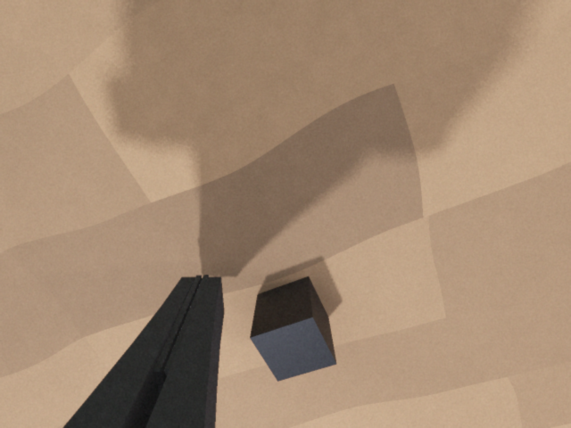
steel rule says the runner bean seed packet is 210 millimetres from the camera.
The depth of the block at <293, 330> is 108 millimetres.
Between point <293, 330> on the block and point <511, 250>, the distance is 102 millimetres.
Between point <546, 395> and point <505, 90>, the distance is 172 millimetres.
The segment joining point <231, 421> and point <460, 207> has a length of 177 millimetres.
